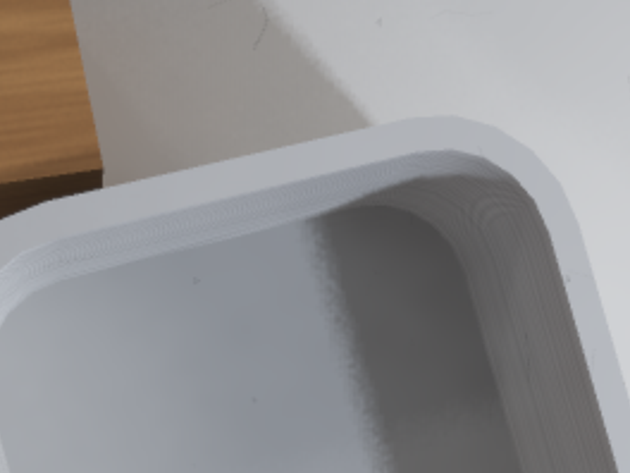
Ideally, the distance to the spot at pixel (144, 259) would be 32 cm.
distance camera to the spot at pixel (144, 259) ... 25.7 cm
